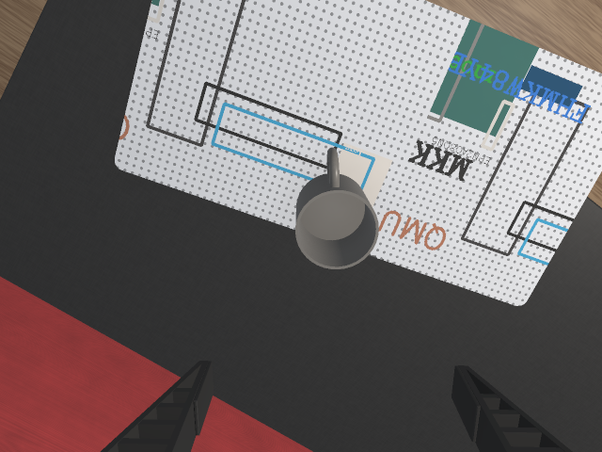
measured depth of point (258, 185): 53.4 cm.
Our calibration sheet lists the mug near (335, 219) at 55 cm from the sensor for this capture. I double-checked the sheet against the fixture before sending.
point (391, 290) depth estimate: 58.7 cm.
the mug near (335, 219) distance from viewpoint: 55 cm.
